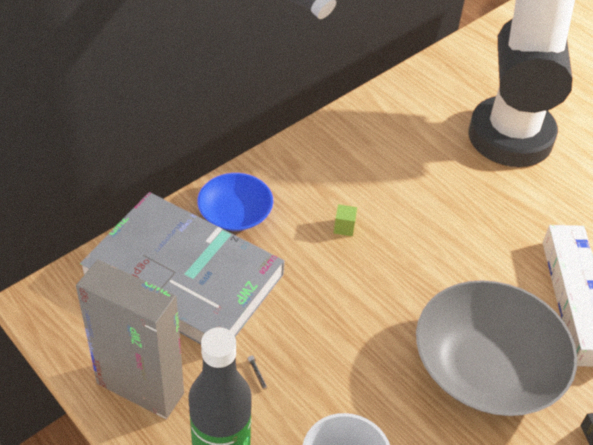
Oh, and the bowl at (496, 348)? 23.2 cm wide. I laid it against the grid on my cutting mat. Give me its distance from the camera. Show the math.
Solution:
Physical span = 23.2 cm, as given
Edge pixels: (422, 311), (570, 385)
Span in the image = sqrt((570 - 422)^2 + (385 - 311)^2) = 165 px
Focal length: about 910 px
Distance from the camera = focal length * physical span / span in the image = 910 * 23.2 / 165 = 128.0 cm
